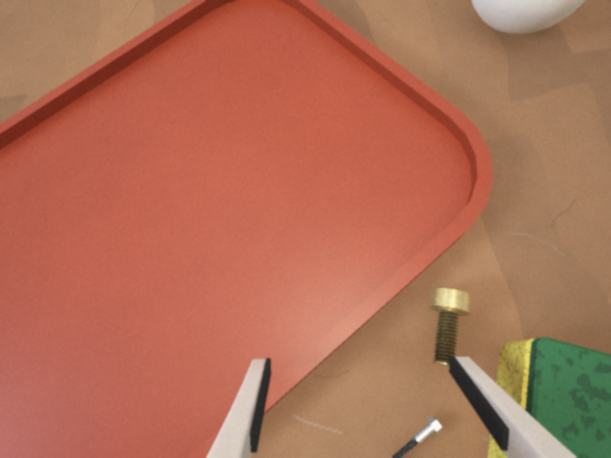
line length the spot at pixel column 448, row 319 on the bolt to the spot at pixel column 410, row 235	3.8 cm
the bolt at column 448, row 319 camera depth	13.5 cm
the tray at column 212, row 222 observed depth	16.6 cm
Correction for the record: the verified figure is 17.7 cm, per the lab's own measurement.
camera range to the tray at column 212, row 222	17.7 cm
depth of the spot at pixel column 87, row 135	20.4 cm
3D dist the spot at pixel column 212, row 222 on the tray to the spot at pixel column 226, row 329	5.2 cm
